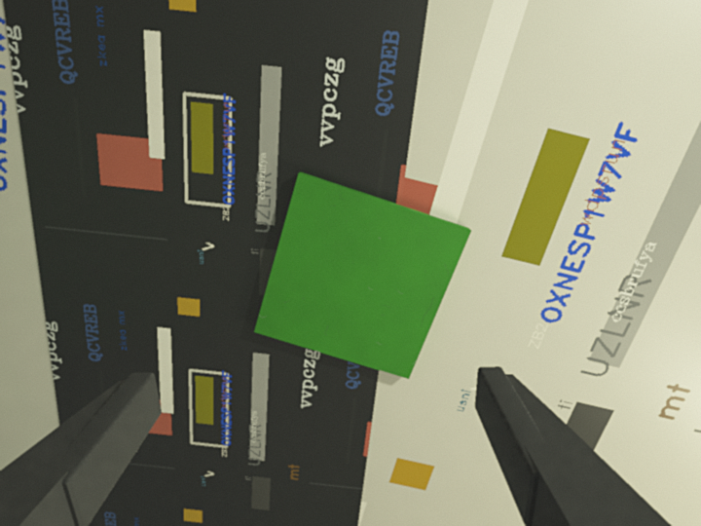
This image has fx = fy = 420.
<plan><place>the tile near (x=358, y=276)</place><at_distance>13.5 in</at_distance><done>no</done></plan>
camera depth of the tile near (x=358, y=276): 9.6 in
